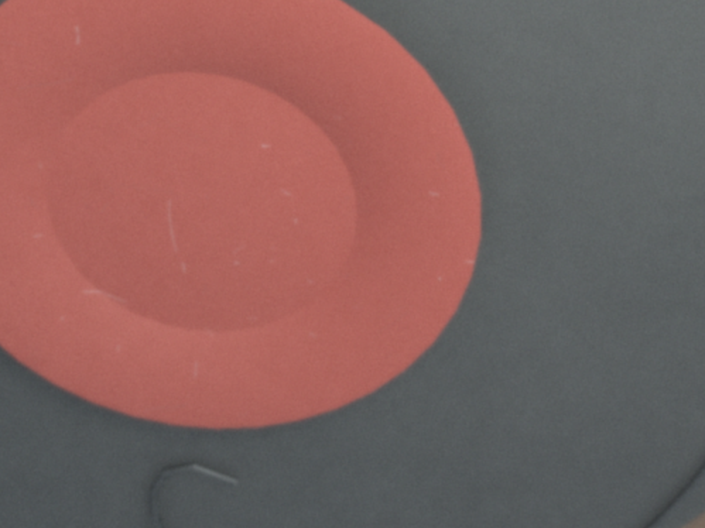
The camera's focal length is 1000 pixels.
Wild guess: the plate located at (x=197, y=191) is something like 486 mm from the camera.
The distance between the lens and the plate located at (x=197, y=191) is 319 mm.
